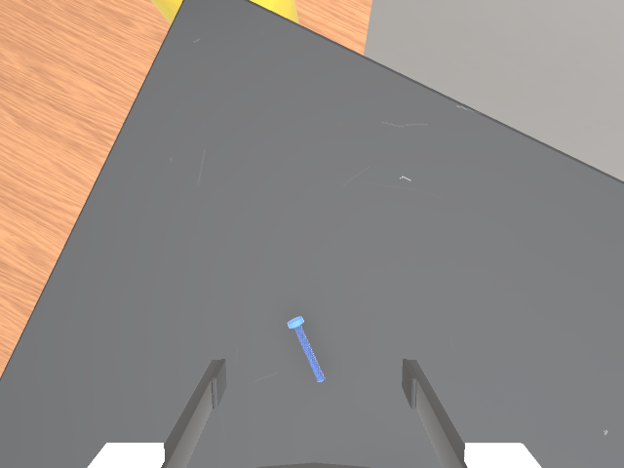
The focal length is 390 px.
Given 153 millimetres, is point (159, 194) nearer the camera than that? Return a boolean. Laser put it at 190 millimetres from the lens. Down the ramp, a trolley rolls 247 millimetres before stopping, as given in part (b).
False
